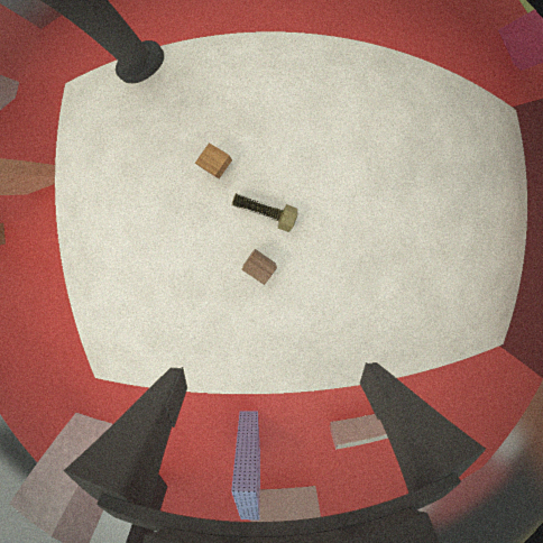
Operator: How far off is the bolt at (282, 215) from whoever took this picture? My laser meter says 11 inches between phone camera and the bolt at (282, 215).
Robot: 11 inches
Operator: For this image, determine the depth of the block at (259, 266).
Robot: around 11.2 inches
